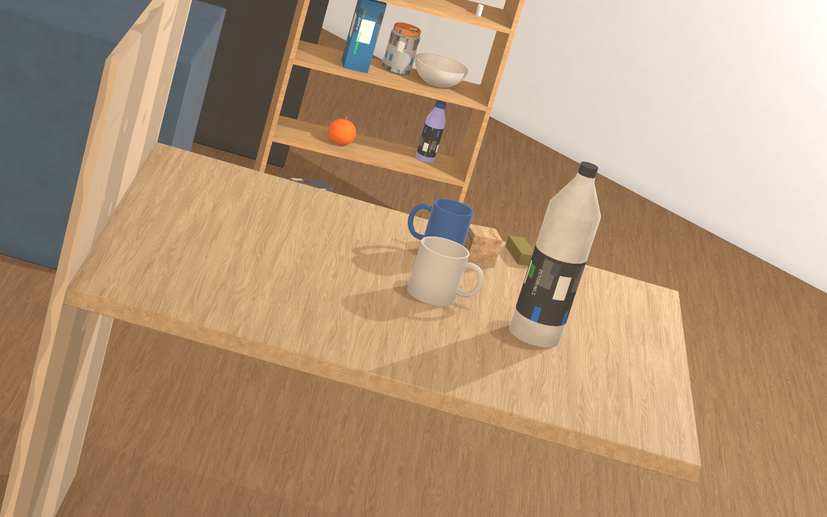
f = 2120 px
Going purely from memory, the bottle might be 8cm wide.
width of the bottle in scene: 9cm.
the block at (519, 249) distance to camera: 384cm.
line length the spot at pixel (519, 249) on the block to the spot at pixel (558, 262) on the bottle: 39cm.
